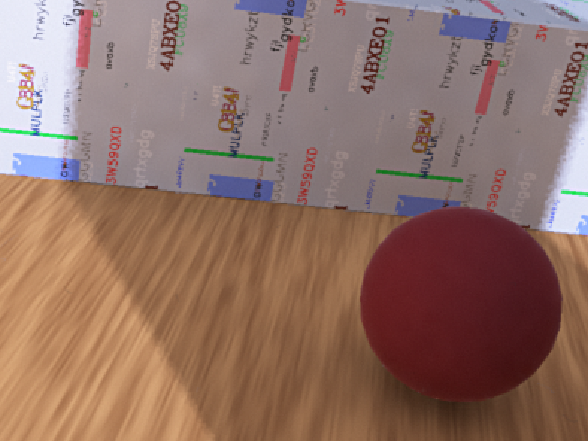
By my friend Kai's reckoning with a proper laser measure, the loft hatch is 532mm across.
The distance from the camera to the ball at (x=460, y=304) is 179mm.
